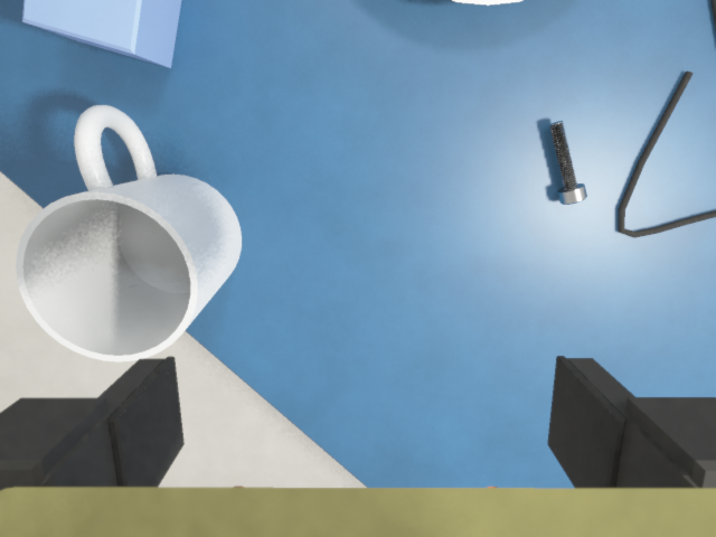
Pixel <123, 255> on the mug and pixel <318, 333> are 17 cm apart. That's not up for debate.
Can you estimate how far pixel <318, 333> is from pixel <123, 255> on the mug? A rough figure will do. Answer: It comes to 17 cm.
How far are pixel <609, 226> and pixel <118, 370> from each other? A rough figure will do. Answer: 147 cm
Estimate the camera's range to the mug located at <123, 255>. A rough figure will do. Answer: It's 37 cm away.
